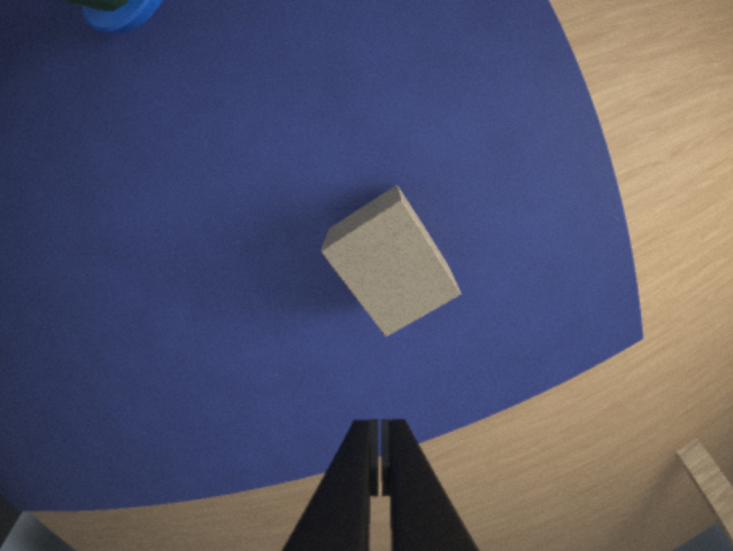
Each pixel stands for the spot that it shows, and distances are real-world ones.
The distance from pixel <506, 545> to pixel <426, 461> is 244.6 cm.
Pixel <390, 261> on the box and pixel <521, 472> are 164.9 cm apart.
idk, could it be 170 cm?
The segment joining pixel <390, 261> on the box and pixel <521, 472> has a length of 164.9 cm.
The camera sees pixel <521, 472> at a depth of 145.5 cm.
